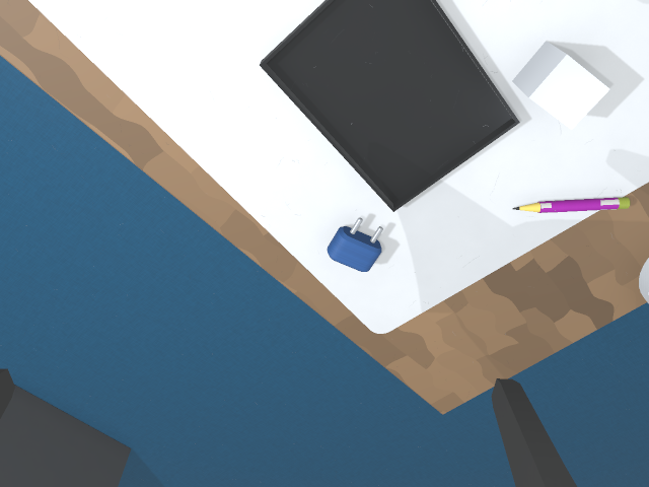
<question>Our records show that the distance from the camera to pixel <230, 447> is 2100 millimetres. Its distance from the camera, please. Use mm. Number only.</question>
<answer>2100</answer>
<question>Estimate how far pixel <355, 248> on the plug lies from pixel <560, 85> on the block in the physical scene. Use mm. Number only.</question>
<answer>186</answer>
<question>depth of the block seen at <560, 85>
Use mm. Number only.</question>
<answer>337</answer>
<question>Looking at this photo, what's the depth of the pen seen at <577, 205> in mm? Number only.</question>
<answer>417</answer>
